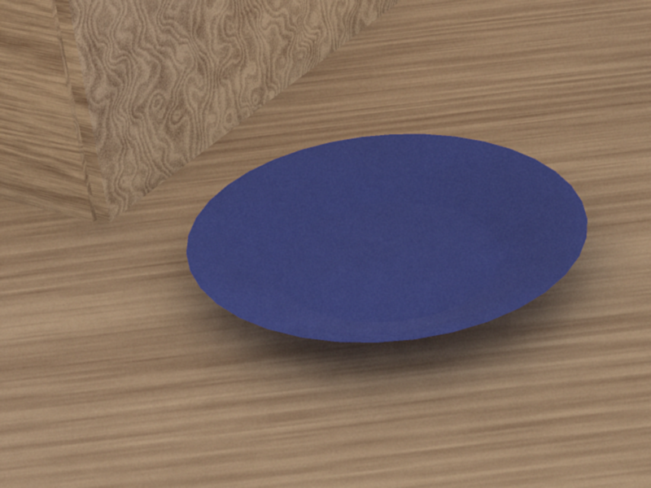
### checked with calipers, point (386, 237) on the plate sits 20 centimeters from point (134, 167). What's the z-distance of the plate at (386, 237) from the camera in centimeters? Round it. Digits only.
107

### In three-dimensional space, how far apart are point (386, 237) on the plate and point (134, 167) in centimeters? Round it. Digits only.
20

